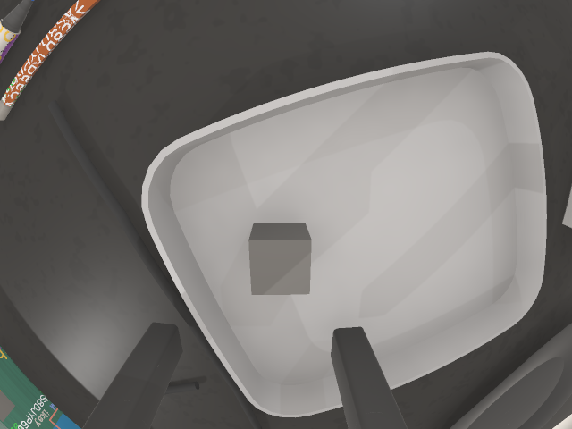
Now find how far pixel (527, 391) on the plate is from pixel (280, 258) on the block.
10.9 in
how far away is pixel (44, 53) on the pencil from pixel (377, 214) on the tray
6.5 in
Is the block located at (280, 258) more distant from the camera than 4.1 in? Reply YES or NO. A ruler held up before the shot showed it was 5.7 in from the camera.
YES
